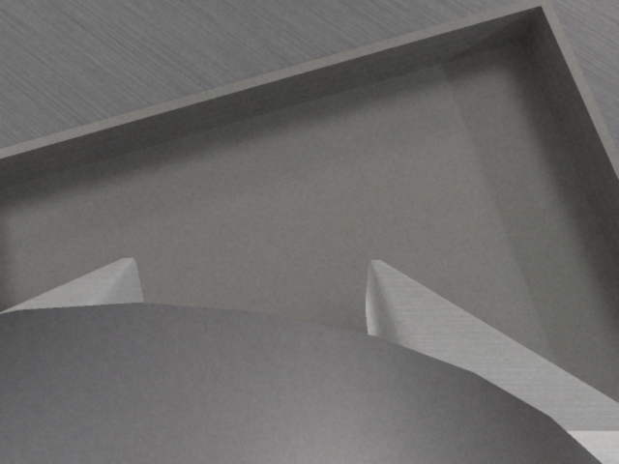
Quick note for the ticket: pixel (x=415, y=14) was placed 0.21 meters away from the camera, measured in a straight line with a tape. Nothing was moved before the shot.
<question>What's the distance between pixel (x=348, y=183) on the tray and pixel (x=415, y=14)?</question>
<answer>Taking depth into account, pixel (x=348, y=183) on the tray and pixel (x=415, y=14) are 0.074 meters apart.</answer>
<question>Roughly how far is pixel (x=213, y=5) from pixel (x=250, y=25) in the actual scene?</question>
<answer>The direct distance between pixel (x=213, y=5) and pixel (x=250, y=25) works out to 0.018 meters.</answer>
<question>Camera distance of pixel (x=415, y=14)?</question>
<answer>Relative to the camera, pixel (x=415, y=14) sits at a depth of 0.21 meters.</answer>
